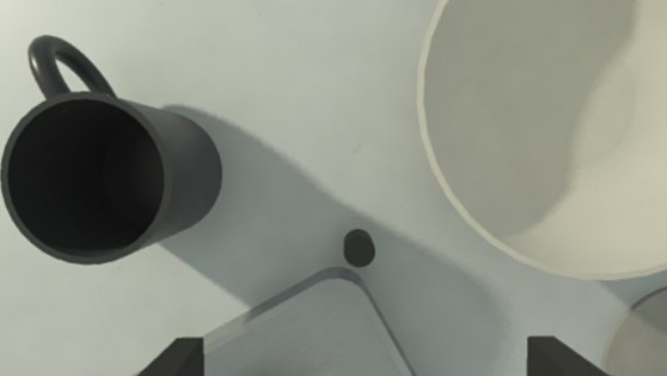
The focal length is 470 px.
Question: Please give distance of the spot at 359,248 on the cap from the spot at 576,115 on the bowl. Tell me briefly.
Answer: roughly 13.6 cm

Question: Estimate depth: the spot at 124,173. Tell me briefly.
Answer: 25.3 cm from the camera.

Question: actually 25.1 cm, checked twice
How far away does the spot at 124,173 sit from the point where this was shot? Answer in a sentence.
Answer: It's 25.1 cm, as stated.

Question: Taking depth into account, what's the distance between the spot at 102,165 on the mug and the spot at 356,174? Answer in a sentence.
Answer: I get 13.7 cm.

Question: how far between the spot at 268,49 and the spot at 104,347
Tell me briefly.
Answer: Straight line: 18.9 cm.

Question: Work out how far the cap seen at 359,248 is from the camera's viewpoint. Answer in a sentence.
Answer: The camera is 23.2 cm from the cap seen at 359,248.

